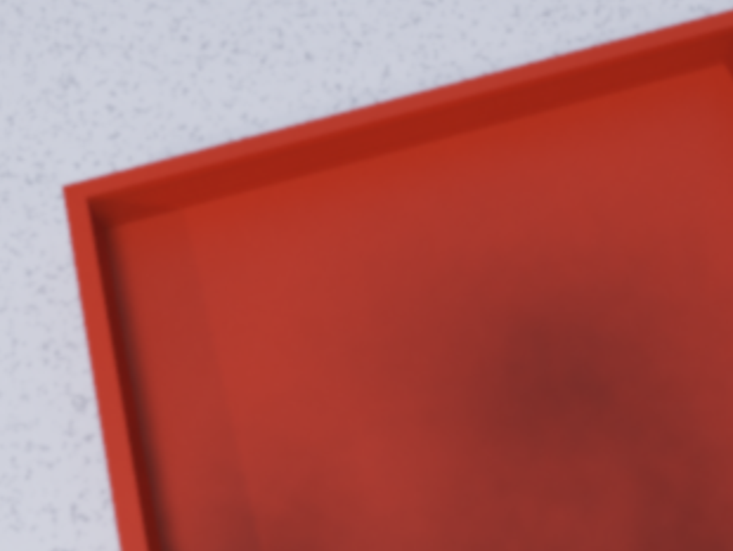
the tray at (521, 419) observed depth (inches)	10
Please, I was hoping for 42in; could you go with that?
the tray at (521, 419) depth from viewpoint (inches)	10
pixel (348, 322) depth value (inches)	10
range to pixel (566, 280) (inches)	10
